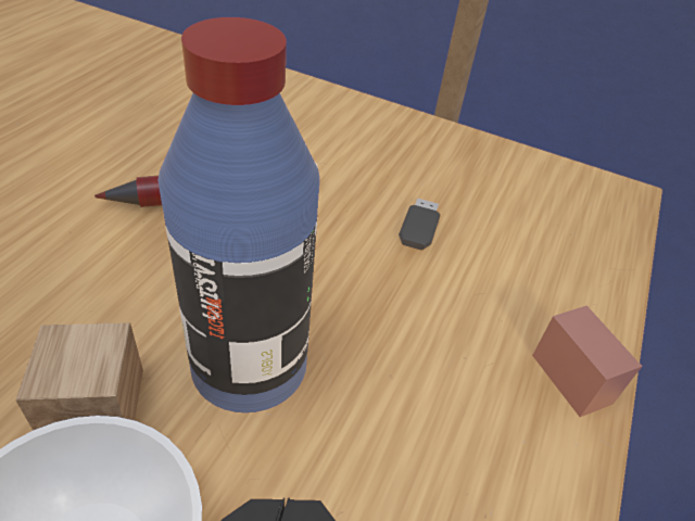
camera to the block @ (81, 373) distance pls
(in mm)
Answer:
228 mm
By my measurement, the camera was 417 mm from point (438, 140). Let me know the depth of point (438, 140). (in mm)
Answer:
417 mm
